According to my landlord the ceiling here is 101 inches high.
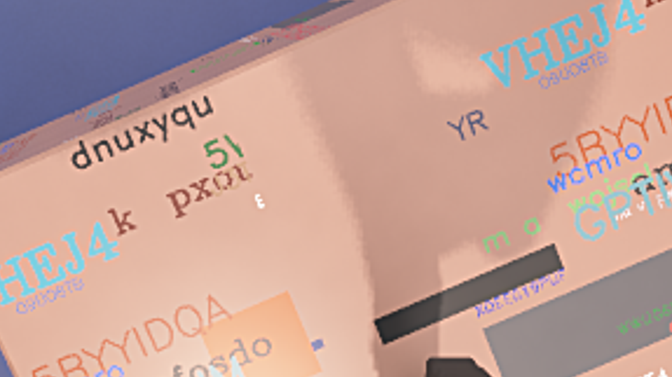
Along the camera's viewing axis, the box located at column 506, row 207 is 6 inches out.
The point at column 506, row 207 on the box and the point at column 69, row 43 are 3 inches apart.
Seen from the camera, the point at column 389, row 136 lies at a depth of 6 inches.
